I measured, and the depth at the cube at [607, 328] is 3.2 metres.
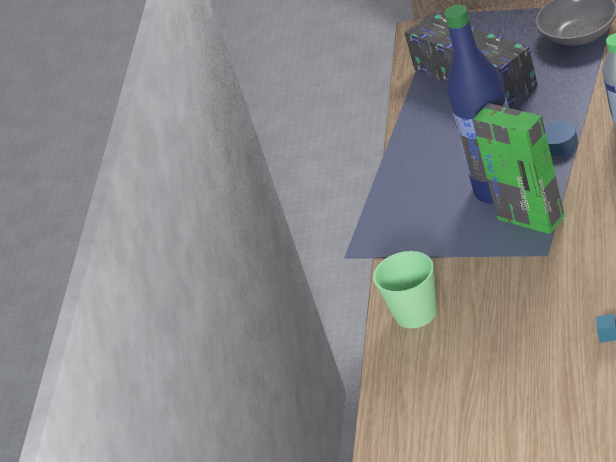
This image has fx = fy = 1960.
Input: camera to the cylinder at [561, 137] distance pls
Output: 3.62 metres.
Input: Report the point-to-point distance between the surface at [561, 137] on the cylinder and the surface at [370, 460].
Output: 0.8 metres.
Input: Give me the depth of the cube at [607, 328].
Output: 3.2 metres.
